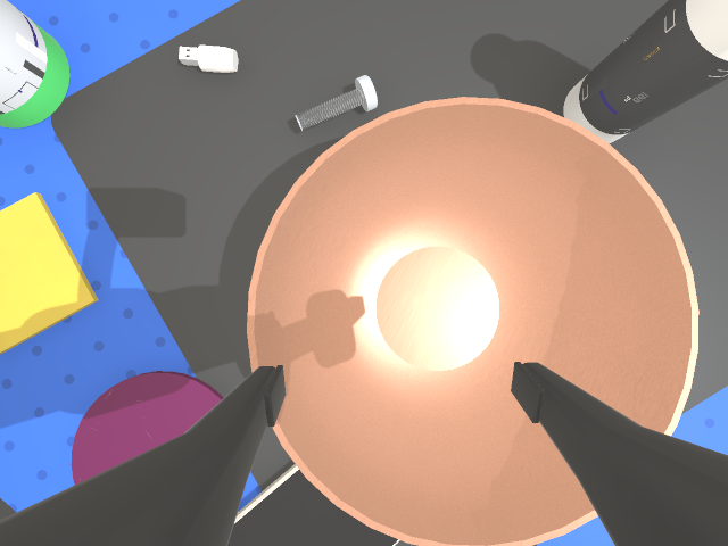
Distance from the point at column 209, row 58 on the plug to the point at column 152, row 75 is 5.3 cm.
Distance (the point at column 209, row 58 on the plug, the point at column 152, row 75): 5.3 cm.
